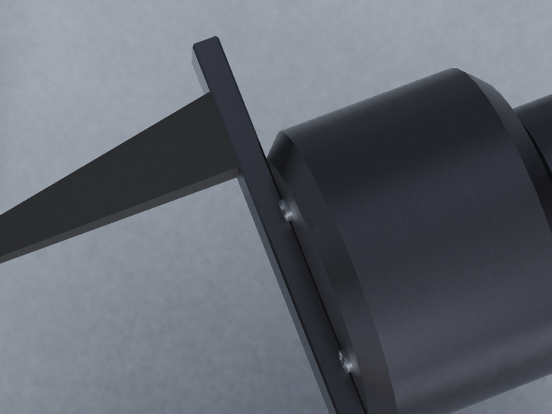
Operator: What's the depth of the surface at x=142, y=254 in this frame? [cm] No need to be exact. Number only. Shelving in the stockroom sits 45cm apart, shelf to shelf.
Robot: 60
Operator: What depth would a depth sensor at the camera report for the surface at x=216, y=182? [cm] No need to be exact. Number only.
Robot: 44
